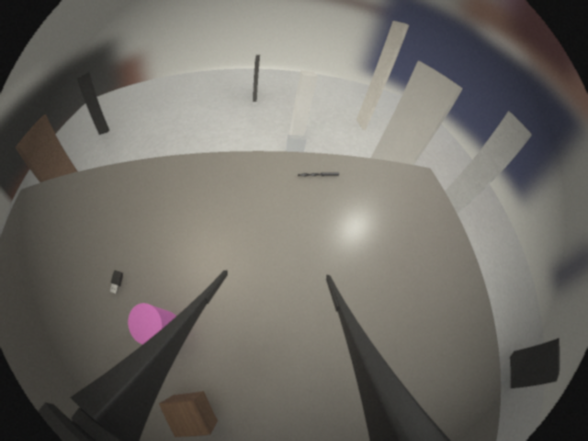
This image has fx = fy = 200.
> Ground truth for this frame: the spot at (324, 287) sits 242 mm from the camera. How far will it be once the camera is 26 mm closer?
216 mm
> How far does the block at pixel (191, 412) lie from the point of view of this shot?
around 106 mm
